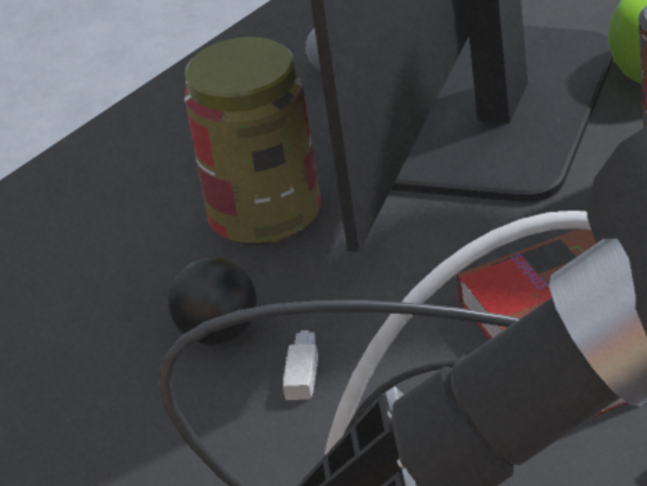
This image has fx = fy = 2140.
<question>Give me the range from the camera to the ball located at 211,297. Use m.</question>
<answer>The depth is 1.37 m.</answer>
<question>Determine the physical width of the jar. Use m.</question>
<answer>It measures about 0.08 m.</answer>
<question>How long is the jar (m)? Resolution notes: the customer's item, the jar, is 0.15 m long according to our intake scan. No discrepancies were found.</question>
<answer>Using the given value, 0.15 m.</answer>
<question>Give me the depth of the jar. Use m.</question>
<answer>It's 1.51 m away.</answer>
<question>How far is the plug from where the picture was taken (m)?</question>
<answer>The depth is 1.43 m.</answer>
